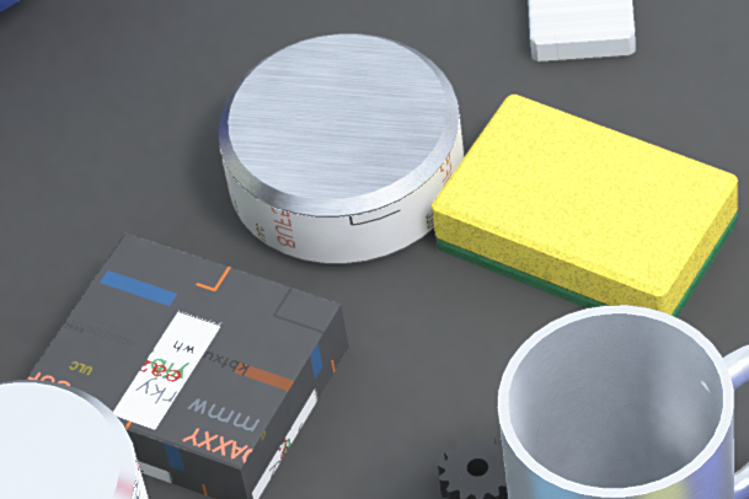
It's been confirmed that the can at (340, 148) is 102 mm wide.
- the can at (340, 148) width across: 102 mm
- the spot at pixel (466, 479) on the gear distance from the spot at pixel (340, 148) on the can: 165 mm
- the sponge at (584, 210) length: 116 mm
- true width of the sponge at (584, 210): 76 mm
